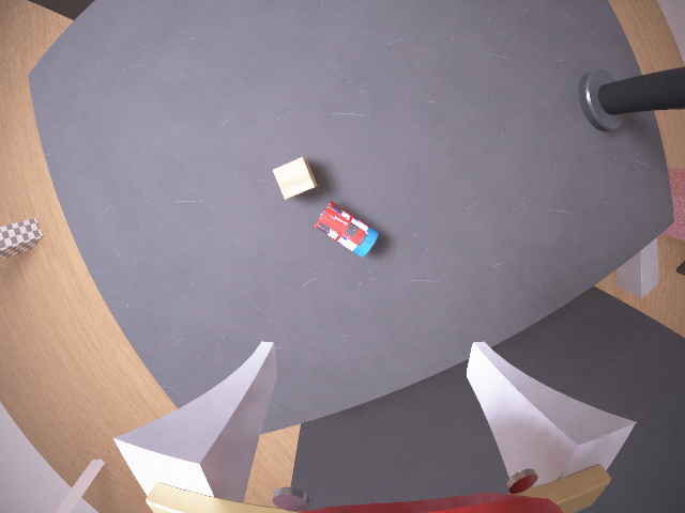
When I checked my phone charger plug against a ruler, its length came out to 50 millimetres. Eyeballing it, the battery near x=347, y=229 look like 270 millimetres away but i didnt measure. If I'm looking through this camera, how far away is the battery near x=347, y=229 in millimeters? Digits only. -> 314
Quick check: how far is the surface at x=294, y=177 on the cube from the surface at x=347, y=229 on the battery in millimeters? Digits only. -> 74
